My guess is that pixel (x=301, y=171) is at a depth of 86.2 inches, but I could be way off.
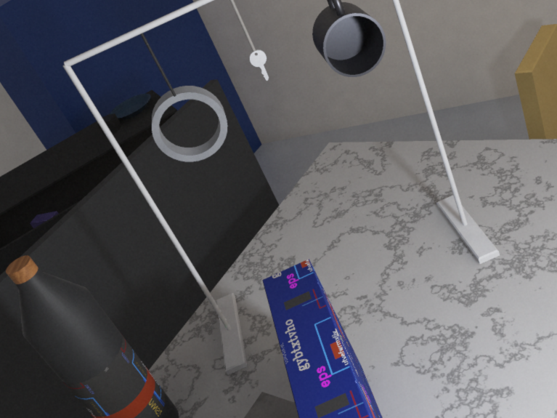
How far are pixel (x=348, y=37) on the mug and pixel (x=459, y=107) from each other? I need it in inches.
90.2 inches
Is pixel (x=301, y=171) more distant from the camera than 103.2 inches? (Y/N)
Y
